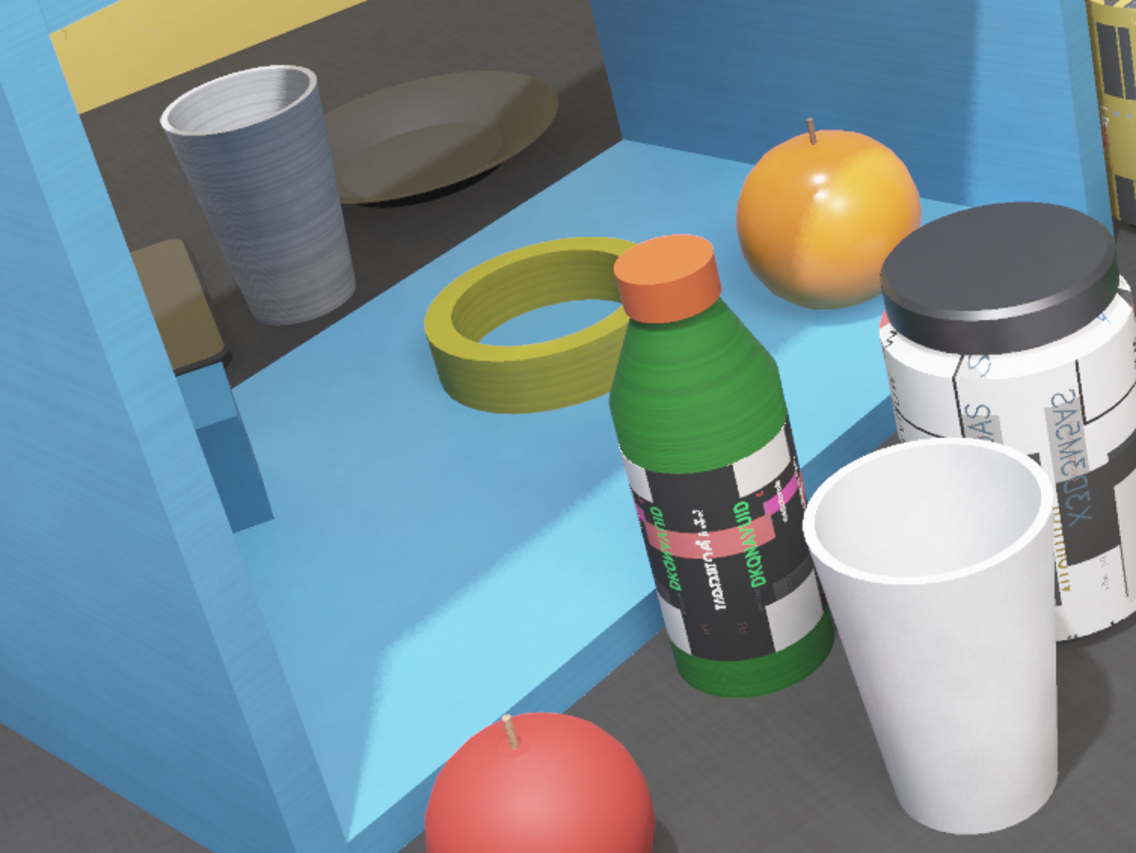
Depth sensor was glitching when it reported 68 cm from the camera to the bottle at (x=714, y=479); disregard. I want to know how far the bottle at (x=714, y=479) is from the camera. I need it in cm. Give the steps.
Real size ≈ 15.1 cm
Edge pixels: (656, 239), (770, 693)
Size in the image = √((770 − 656)² + (693 − 239)²) = 468 px
Focal length ≈ 2180 px
Depth = focal length × real size ÷ size in the image = 2180 × 15.1 ÷ 468 = 70.3 cm
